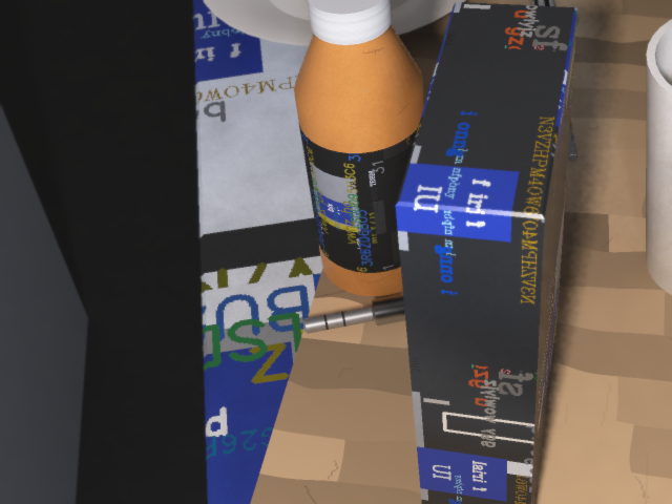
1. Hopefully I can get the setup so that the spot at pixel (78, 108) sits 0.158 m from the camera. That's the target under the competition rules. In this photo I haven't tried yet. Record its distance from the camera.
2.121 m
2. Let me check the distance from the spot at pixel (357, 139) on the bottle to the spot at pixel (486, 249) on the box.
0.14 m
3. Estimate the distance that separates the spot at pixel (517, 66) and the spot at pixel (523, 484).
0.135 m
